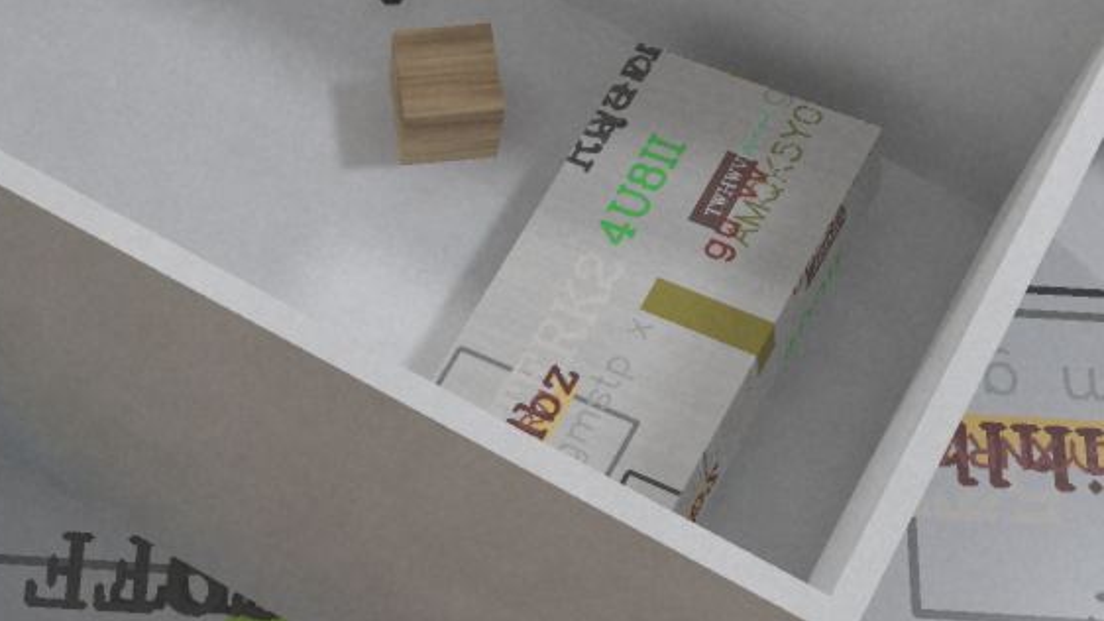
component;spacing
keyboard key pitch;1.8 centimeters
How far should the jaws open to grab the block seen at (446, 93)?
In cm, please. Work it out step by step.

Distance ≈ 81.8 cm
Endpoints: (392, 98), (502, 88)
Apparent size = sqrt((502 - 392)^2 + (98 - 88)^2) = 110 px
Focal length ≈ 2400 px
Actual size = distance * apparent size / focal length = 81.8 * 110 / 2400 = 3.7 cm
